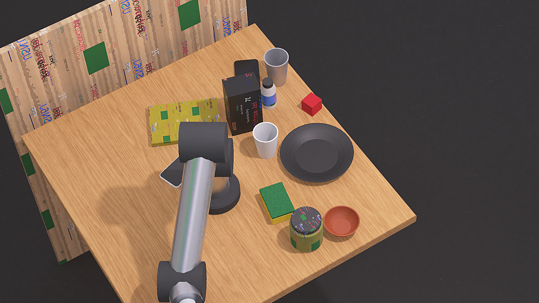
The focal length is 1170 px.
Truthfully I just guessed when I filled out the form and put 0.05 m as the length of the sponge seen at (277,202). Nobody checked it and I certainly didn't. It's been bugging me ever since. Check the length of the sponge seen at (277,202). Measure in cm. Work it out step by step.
Depth ≈ 306.8 cm
Edge pixels: (269, 185), (285, 220)
Apparent span = √((285 − 269)² + (220 − 185)²) = 38 px
Actual span = depth × apparent span ÷ focal length = 306.8 × 38 ÷ 1170 = 10.0 cm
